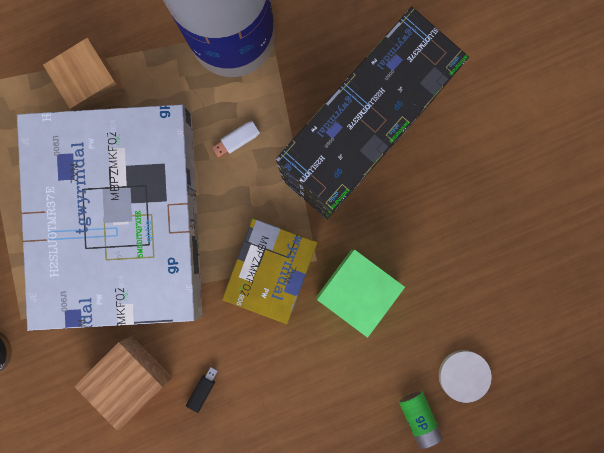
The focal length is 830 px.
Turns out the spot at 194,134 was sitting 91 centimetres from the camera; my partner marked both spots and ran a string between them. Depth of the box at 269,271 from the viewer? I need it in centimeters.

Approximately 87 centimetres

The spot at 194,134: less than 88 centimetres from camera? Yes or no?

No

